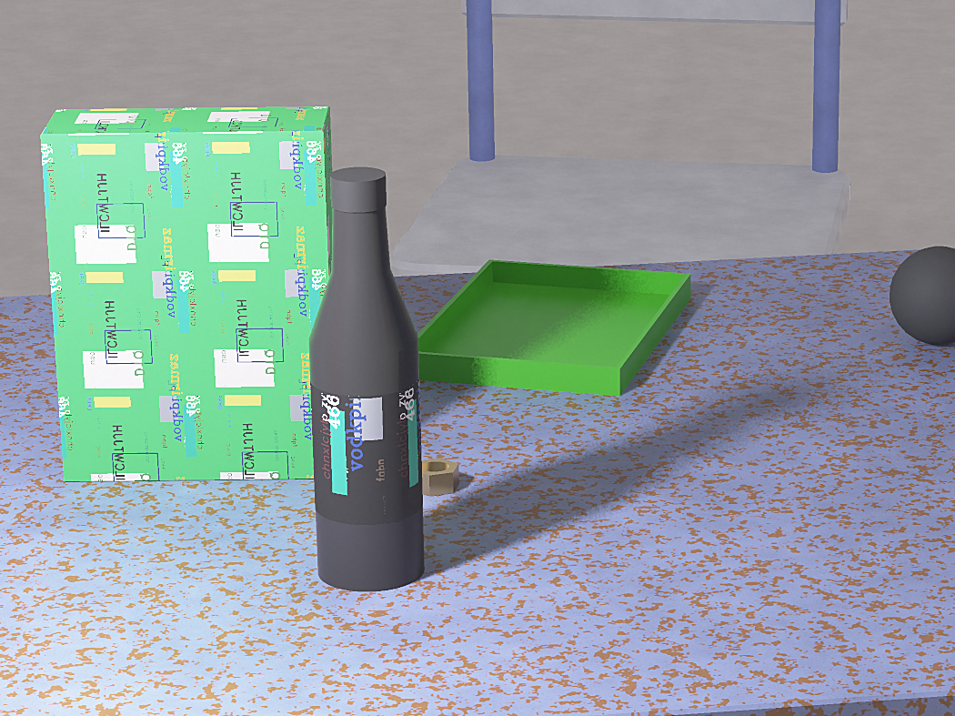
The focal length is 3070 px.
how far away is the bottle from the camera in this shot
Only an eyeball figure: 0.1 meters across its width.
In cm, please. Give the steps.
Real size: about 5.9 cm
Edges: (311, 381), (419, 377)
Size in the image = sqrt((419 - 311)^2 + (381 - 377)^2) = 108 px
Depth = focal length * real size / size in the image = 3070 * 5.9 / 108 = 167.7 cm
